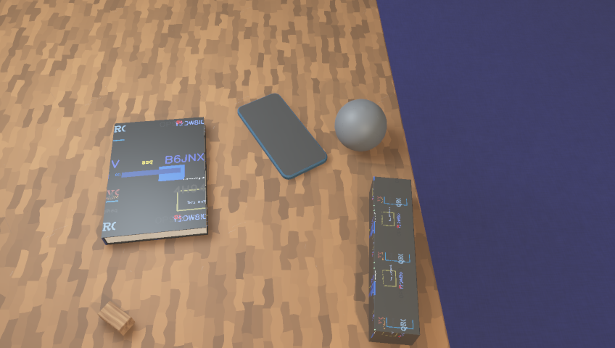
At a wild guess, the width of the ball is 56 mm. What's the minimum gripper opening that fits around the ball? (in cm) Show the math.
Distance from the camera ≈ 62.9 cm
Edge pixels: (342, 106), (379, 143)
Size in pixels = √((379 − 342)² + (143 − 106)²) = 52 px
Focal length ≈ 480 px
Real size = distance from the camera × size in pixels ÷ focal length = 62.9 × 52 ÷ 480 = 6.8 cm
